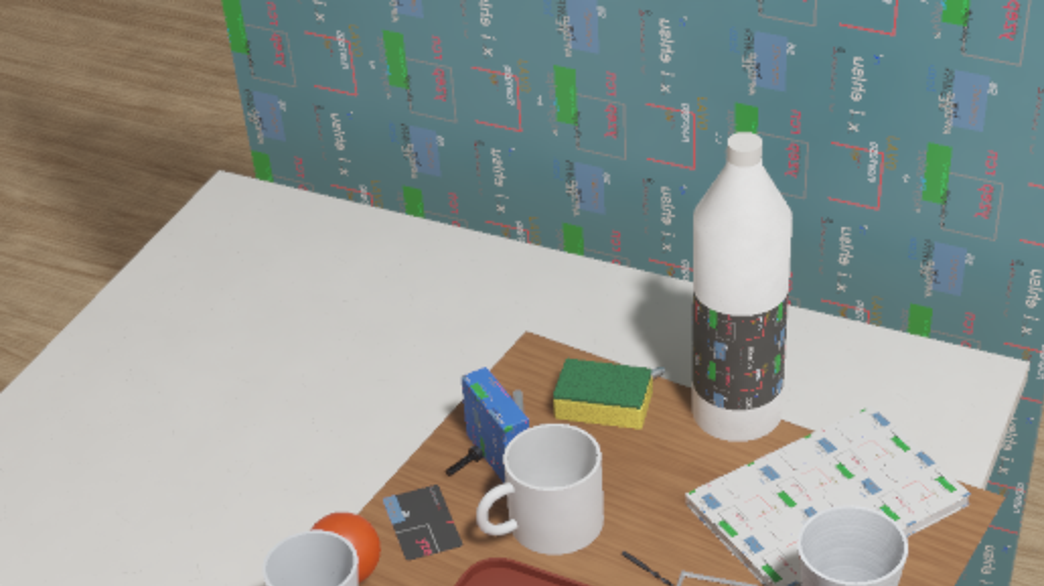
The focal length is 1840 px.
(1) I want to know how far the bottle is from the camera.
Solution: About 164 centimeters
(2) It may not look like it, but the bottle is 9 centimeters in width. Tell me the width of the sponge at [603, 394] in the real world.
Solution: About 6 centimeters
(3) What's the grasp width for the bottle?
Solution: 9 centimeters
